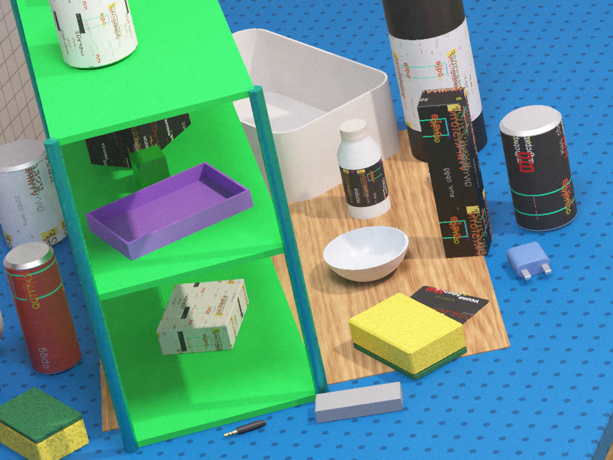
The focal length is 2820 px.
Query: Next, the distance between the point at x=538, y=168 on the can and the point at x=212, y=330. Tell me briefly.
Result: They're about 1.3 ft apart.
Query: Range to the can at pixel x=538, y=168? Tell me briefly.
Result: Somewhere near 9.7 ft.
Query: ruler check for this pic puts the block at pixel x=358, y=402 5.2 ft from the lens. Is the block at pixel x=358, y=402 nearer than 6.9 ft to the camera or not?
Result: yep
